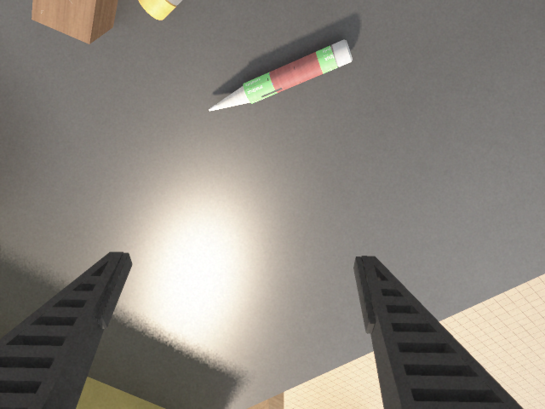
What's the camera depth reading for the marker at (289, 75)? 0.228 metres.
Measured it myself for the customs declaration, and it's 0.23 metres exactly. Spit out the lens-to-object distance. 0.23 metres.
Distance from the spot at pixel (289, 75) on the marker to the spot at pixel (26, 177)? 0.22 metres.
